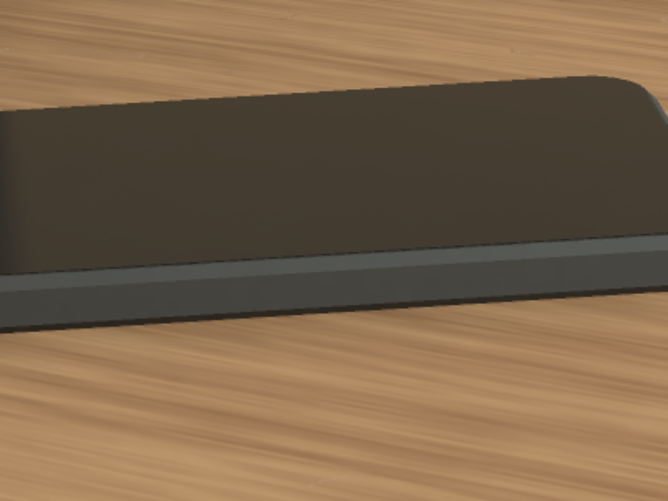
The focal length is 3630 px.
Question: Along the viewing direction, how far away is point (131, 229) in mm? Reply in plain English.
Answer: Point (131, 229) sits about 491 millimeters away.

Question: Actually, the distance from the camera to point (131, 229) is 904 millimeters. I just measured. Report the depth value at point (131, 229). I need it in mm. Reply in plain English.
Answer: No need to estimate: it's 904 millimeters.

